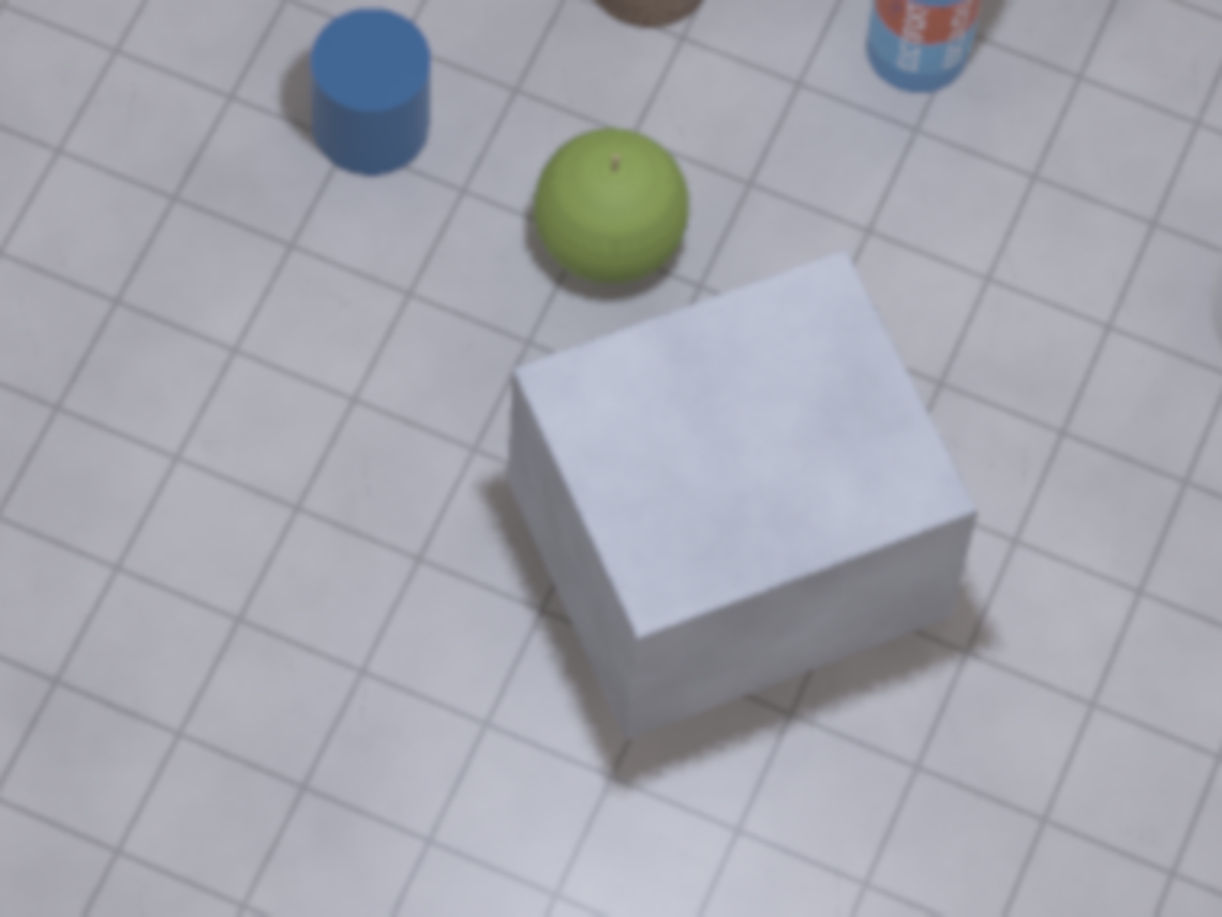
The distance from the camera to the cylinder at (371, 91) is 1.86 m.
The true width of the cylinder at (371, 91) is 0.04 m.
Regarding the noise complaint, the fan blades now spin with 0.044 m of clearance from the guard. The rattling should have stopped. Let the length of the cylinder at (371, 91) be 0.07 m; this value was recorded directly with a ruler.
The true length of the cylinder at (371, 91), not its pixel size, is 0.07 m.
